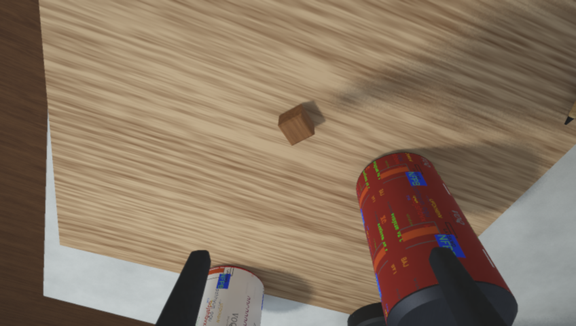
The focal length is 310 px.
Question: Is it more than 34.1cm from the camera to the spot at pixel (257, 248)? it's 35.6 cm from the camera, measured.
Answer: Yes

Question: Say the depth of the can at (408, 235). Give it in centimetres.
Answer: About 20.1cm

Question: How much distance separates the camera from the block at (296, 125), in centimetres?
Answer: About 24.1cm

